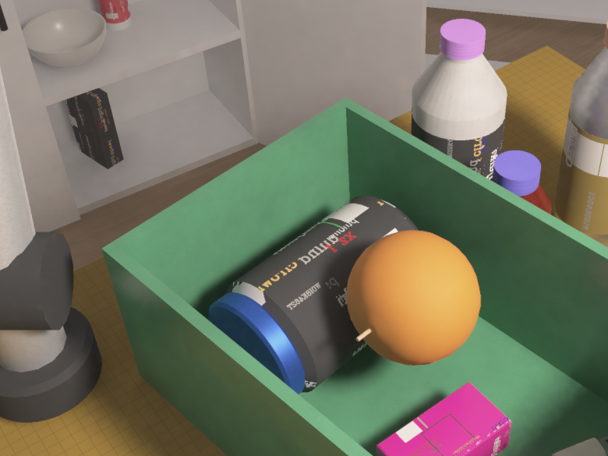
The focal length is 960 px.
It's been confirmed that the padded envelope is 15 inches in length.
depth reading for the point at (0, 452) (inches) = 24
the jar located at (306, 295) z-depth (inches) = 23
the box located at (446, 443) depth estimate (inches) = 22
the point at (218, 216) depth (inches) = 24
